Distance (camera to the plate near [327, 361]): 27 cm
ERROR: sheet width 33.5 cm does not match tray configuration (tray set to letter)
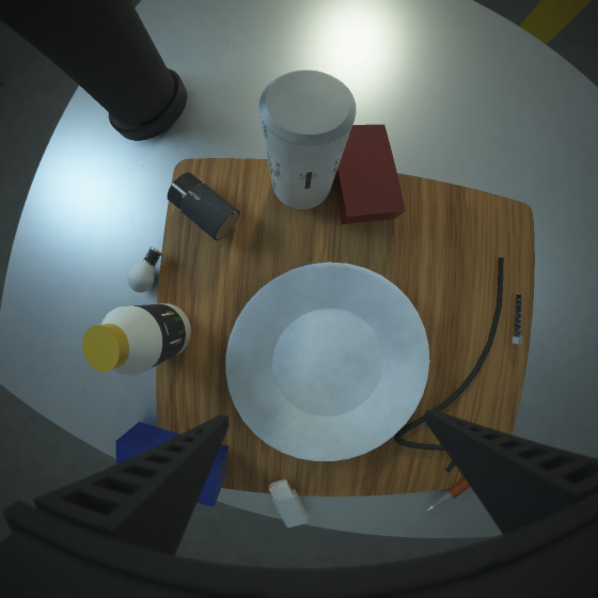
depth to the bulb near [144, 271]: 24.9 cm
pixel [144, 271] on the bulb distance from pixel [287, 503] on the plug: 25.7 cm
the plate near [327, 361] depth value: 27 cm
